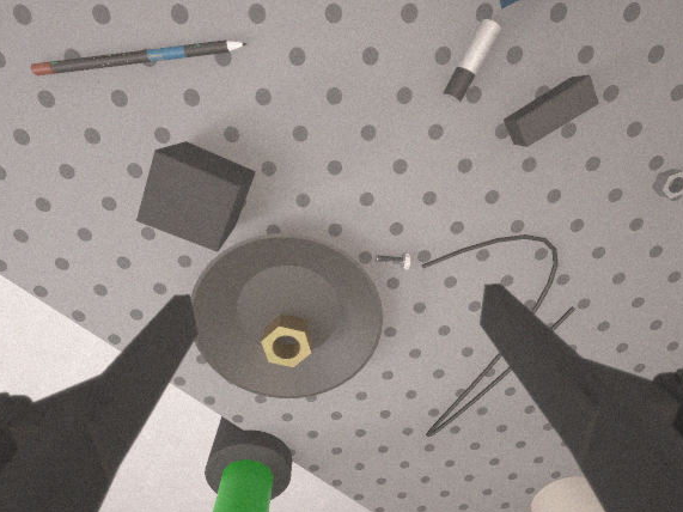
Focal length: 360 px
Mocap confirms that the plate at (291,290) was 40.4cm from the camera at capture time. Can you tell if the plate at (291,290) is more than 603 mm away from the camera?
No.
